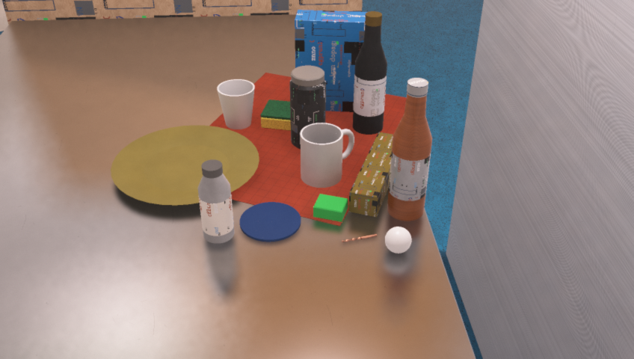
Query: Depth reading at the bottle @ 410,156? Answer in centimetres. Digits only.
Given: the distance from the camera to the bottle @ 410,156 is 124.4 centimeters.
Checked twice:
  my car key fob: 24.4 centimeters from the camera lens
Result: 124.4
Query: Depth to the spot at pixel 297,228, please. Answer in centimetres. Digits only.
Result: 130.1
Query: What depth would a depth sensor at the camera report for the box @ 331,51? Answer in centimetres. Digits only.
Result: 161
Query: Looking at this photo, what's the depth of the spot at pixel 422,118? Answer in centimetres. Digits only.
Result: 122.1
